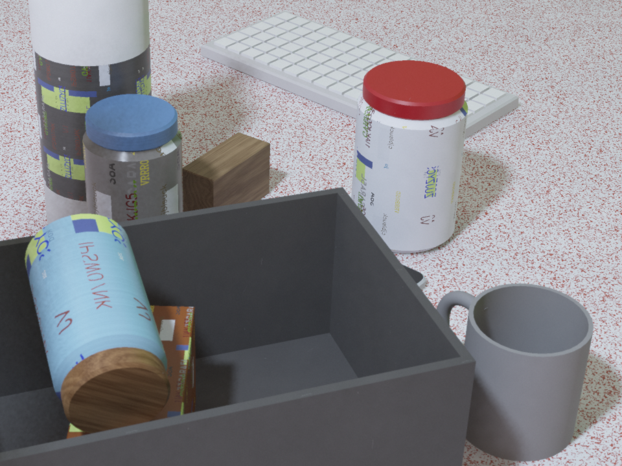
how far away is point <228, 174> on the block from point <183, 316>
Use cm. 24.4 cm.
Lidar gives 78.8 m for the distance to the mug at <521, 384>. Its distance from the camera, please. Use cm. I think there's been a mix-up: it looks like 78.8 cm, not 78.8 m.
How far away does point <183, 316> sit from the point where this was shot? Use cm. 80.3 cm.
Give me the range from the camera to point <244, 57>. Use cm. 129 cm.
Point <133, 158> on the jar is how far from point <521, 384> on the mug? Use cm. 31.5 cm.
